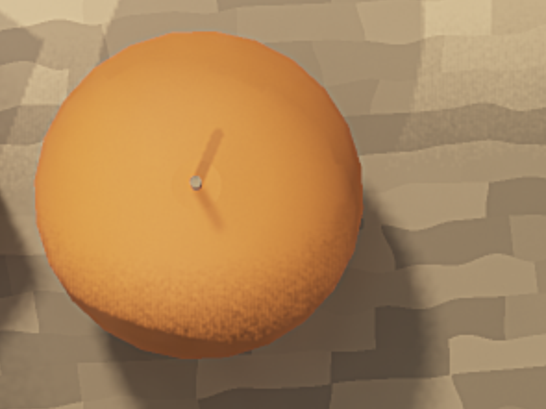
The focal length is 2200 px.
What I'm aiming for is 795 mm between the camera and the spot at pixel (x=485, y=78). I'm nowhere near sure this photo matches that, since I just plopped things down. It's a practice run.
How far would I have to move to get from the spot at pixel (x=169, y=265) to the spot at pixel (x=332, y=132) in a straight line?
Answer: 49 mm
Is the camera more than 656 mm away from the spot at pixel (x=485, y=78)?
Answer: no
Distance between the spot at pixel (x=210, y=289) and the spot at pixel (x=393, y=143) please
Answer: 87 mm
